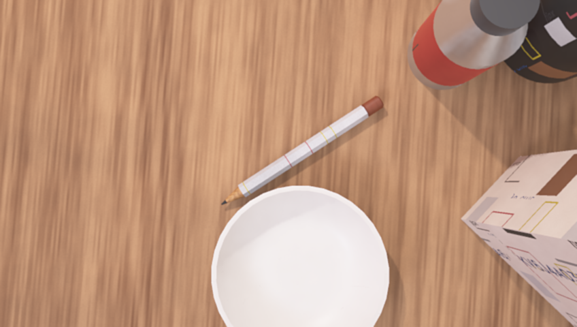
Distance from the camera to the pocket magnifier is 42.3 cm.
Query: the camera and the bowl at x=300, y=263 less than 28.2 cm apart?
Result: No.
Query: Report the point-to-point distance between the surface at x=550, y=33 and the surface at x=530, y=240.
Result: ~11.9 cm.
